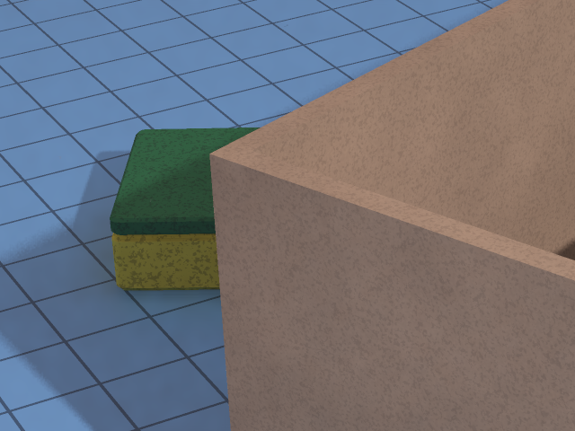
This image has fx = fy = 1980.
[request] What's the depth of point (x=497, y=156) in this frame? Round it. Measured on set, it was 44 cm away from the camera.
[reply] 44 cm
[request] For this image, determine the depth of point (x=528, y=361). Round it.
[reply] about 34 cm
